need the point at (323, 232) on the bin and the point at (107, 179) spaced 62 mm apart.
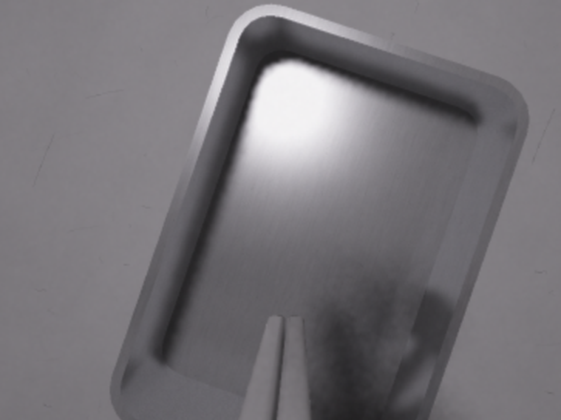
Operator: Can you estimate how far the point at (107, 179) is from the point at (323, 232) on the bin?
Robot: 169 mm.
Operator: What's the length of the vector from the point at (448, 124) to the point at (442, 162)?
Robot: 29 mm.
